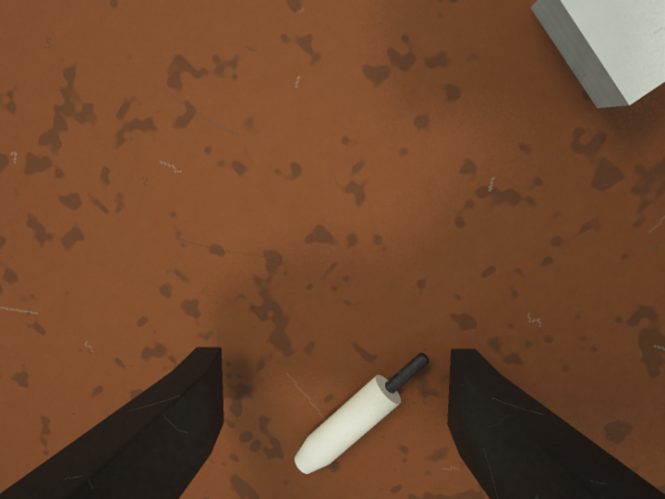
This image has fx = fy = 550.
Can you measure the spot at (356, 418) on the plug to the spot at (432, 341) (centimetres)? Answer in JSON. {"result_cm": 2.9}
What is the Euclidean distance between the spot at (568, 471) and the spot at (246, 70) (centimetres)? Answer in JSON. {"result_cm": 11.4}
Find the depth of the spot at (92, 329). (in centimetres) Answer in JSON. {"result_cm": 16.6}
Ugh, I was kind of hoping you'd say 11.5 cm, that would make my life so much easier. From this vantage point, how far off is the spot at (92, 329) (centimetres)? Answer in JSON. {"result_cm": 16.6}
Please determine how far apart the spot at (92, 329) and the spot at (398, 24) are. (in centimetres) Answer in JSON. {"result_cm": 12.2}
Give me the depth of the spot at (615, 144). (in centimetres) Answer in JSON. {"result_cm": 13.2}
